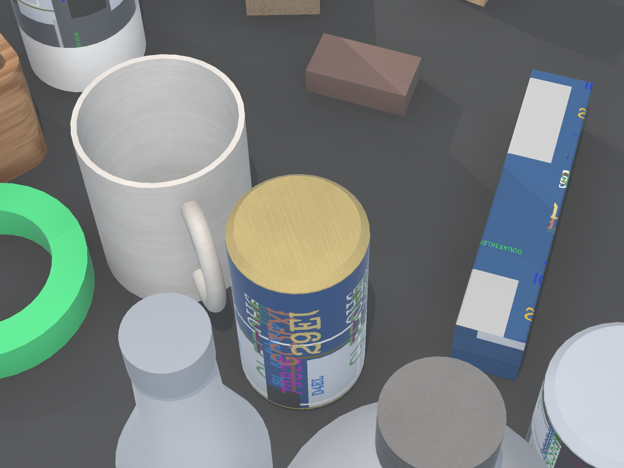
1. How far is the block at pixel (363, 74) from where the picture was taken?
about 72.8 centimetres
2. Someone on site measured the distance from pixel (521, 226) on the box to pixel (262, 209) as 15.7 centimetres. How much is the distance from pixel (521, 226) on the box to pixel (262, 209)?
15.7 centimetres
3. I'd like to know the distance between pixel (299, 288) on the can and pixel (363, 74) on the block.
about 23.6 centimetres
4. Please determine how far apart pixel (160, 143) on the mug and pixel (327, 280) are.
about 18.5 centimetres
